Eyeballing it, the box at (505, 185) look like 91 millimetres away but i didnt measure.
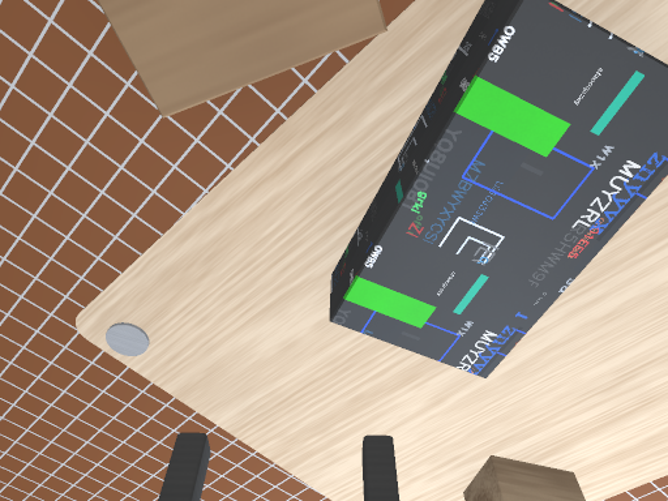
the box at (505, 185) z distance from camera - 161 millimetres
